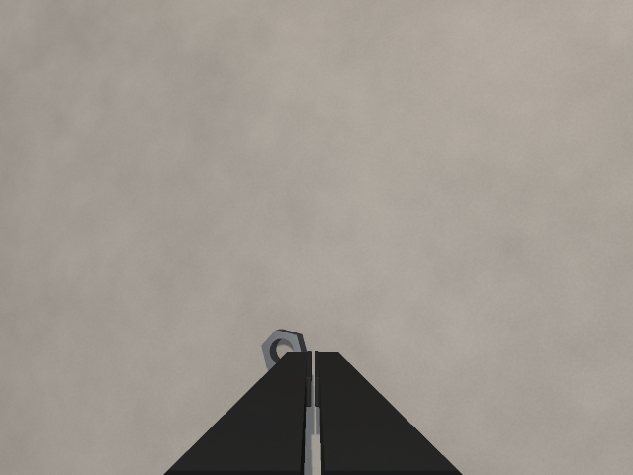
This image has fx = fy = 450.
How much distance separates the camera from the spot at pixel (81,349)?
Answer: 22 centimetres.
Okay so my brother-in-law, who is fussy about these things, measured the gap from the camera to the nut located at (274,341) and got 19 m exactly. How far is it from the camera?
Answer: Roughly 18.9 centimetres. The 19 m figure must have the wrong number or unit.
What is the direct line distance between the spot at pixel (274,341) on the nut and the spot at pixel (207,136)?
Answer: 10.5 centimetres.
